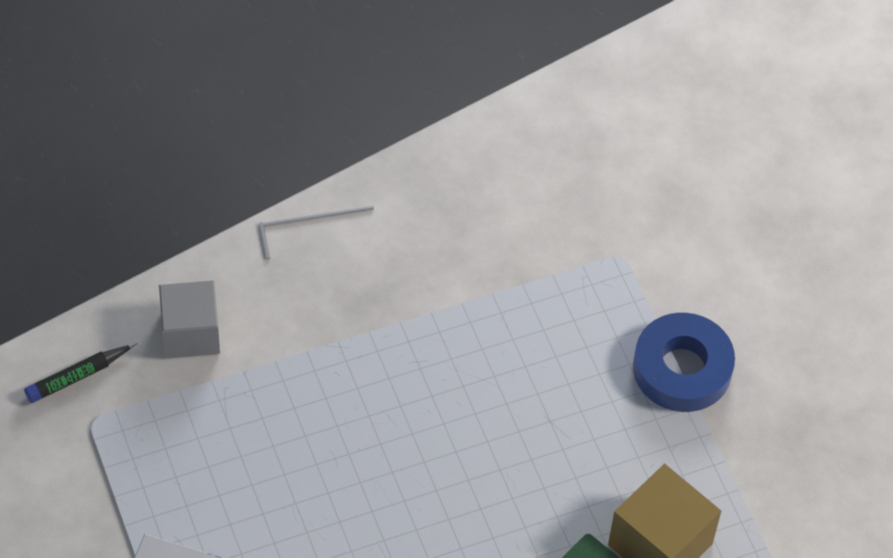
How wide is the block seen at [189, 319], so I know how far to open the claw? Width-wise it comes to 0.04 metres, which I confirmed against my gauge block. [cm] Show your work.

True size ≈ 4.0 cm (your figure)
Answer: 4.0 cm
